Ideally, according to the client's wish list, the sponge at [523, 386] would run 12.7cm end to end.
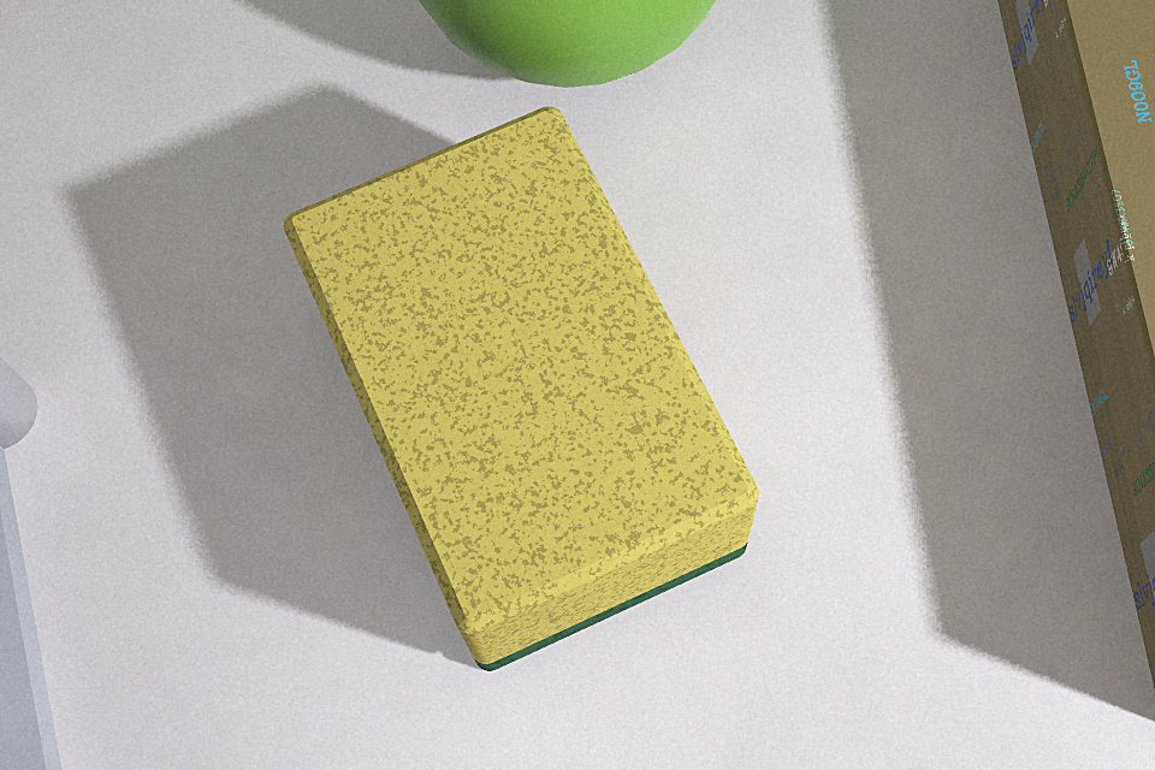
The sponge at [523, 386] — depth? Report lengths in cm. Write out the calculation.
True size ~ 9.0 cm
Endpoints: (425, 157), (630, 607)
Size in pixels = sqrt((630 - 425)**2 + (607 - 157)**2) = 494 px
Focal length ~ 1580 px
Distance from the camera = focal length * true size / size in pixels = 1580 * 9.0 / 494 = 28.8 cm
